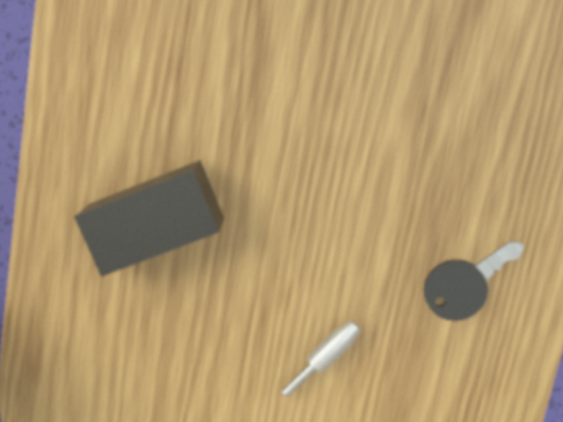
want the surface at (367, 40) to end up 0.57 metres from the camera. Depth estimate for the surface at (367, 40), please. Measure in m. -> 0.349
